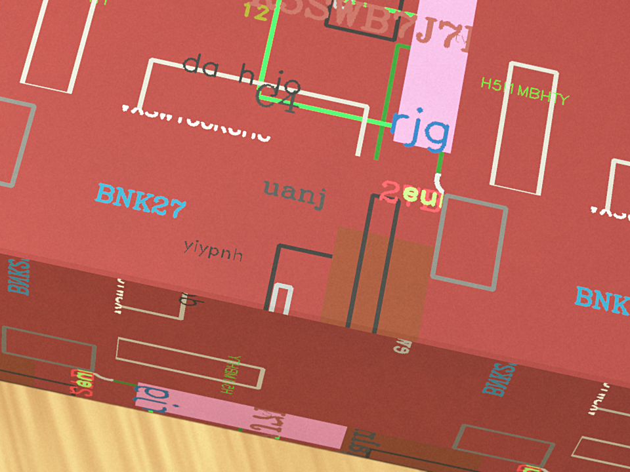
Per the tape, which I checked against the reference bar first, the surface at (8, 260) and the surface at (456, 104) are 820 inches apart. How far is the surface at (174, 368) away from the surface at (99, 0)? ~3 inches
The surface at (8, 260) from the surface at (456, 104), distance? I think there's been a mix-up: it looks like 3.8 inches, not 820 inches.
